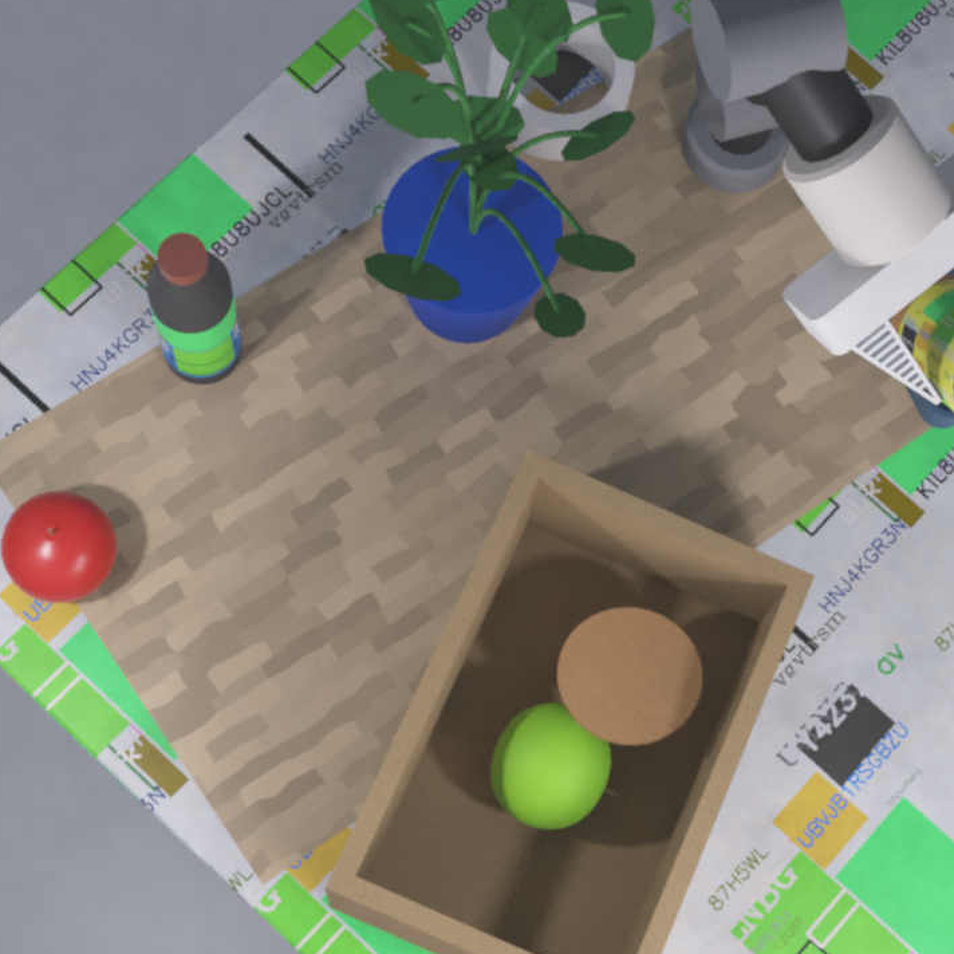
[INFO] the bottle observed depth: 4.6 feet
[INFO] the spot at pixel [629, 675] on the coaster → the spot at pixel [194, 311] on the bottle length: 1.2 feet
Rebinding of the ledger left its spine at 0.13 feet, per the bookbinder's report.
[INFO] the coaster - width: 0.3 feet
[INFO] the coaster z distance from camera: 4.6 feet
